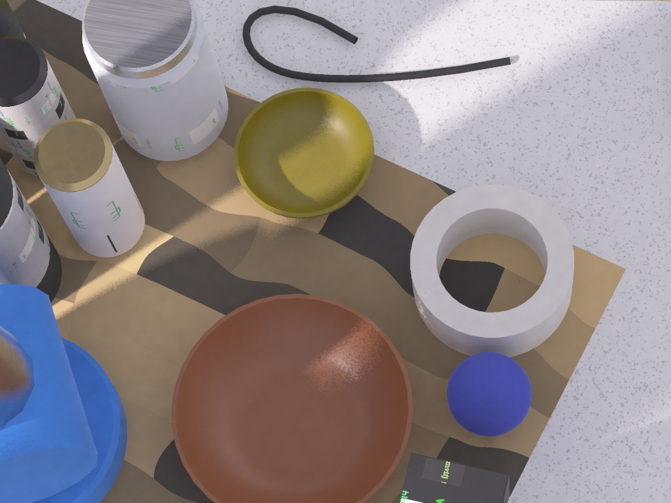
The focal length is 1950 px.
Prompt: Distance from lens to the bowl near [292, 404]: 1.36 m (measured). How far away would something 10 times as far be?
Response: 13.6 m

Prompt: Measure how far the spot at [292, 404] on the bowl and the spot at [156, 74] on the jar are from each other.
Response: roughly 0.25 m

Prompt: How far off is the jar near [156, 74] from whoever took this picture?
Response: roughly 1.31 m

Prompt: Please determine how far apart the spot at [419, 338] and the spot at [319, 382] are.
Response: roughly 0.08 m

